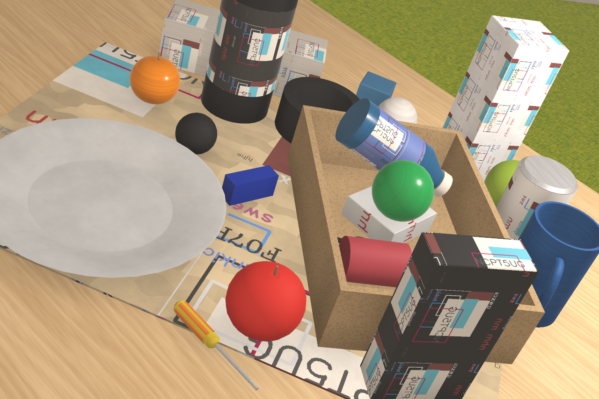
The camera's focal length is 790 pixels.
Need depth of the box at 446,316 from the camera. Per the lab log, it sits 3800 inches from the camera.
3800 inches can't be right. It looks like about 25.1 inches.
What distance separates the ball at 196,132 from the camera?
Roughly 34.7 inches.
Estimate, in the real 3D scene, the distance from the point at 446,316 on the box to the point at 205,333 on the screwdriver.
Roughly 8.2 inches.
